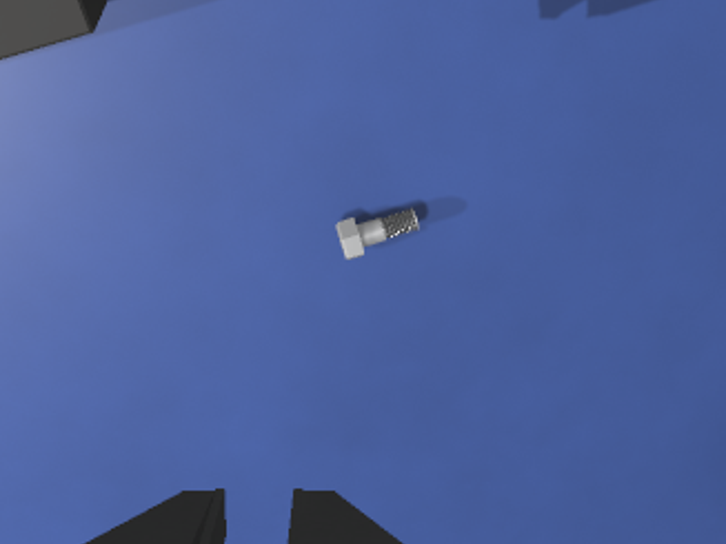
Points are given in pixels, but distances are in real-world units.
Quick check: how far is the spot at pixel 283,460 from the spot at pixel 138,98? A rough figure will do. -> approx. 15cm
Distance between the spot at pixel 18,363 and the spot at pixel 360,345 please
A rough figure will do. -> approx. 12cm
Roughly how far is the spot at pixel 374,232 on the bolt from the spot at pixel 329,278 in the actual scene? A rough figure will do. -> approx. 3cm
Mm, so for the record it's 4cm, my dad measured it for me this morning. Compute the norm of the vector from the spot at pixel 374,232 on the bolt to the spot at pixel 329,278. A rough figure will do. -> 4cm
